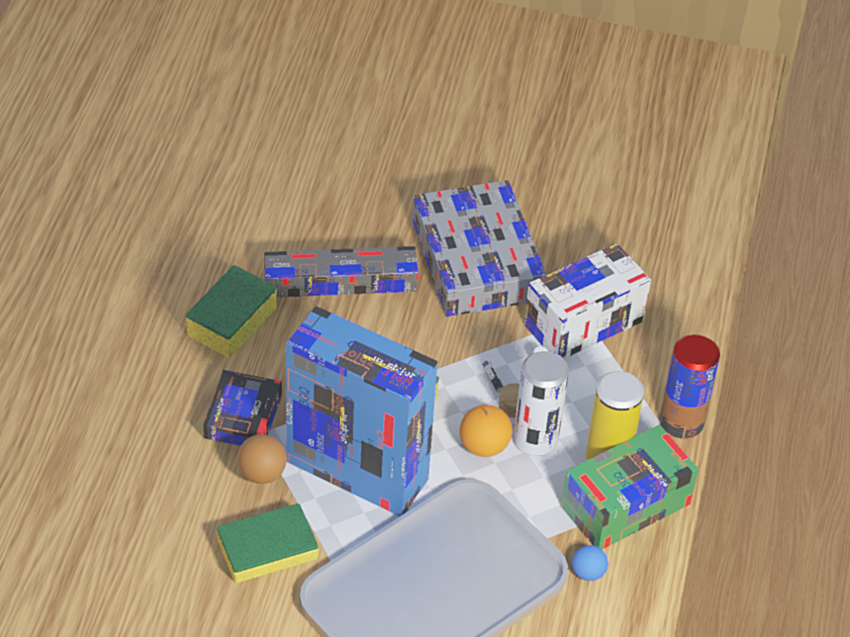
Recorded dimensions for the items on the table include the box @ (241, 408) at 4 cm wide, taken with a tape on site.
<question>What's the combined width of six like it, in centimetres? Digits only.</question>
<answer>24</answer>
